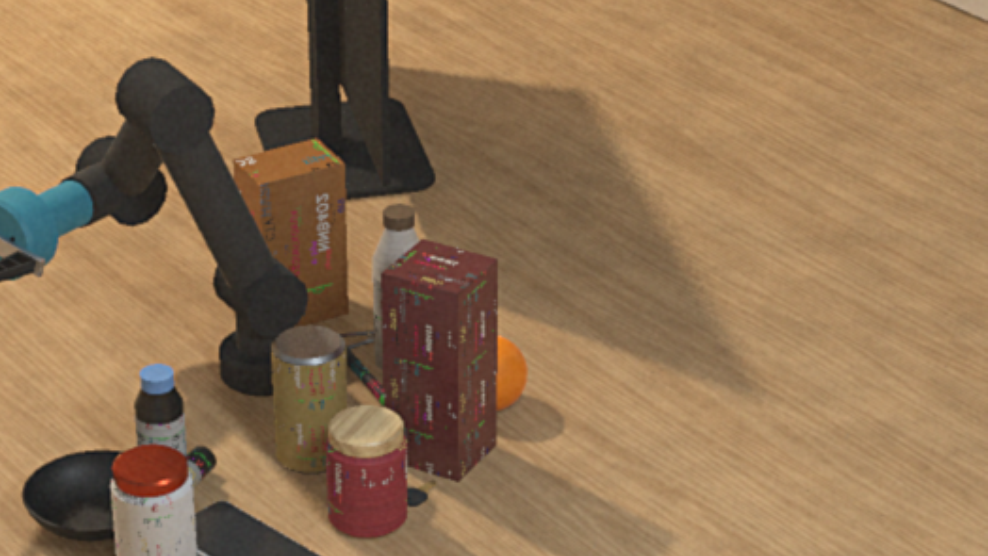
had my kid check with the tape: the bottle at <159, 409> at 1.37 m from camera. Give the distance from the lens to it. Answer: 1.37 m
